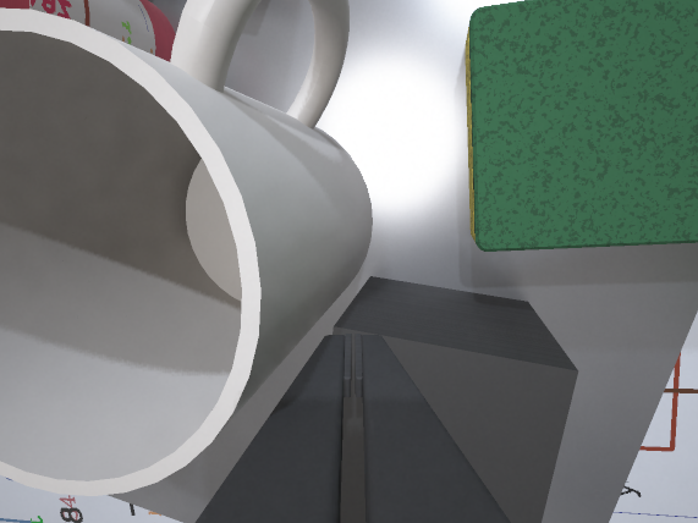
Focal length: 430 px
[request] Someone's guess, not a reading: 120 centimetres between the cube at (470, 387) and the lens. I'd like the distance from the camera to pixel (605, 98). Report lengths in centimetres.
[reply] about 11.8 centimetres
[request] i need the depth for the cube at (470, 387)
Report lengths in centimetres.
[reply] about 10.7 centimetres
